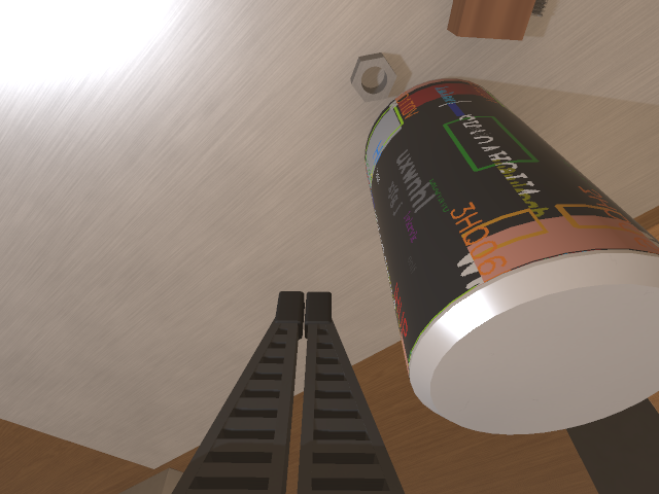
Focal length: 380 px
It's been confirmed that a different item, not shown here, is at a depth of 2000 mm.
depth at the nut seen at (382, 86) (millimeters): 159
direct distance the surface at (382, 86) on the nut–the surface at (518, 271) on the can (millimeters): 113
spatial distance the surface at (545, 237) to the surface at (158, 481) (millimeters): 2797
